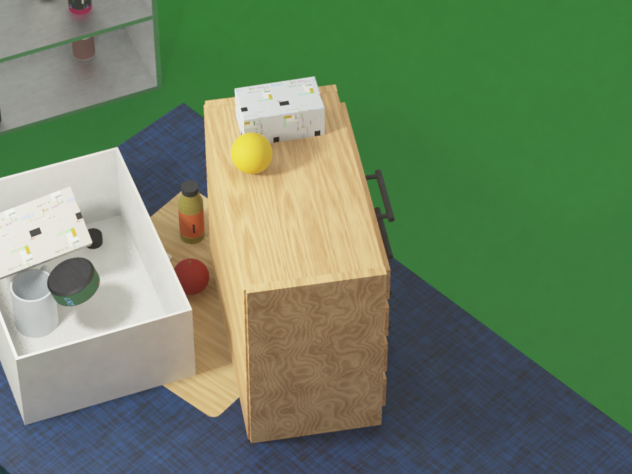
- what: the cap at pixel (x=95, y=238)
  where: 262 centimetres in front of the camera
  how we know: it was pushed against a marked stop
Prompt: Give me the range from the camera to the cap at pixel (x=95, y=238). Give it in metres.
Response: 2.62 m

